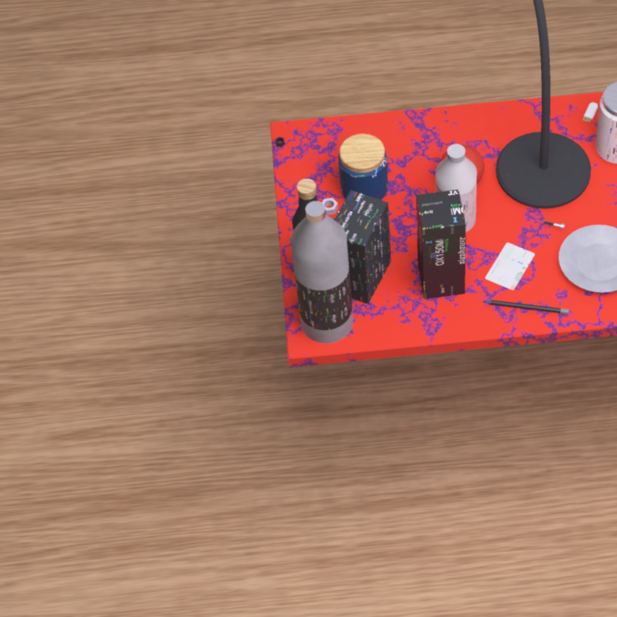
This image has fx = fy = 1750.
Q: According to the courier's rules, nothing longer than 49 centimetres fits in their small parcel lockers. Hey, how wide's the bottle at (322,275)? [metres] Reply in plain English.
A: 0.09 meters wide.
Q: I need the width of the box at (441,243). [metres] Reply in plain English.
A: 0.08 meters or so.
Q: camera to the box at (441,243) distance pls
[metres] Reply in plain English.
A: That's 2.84 meters.
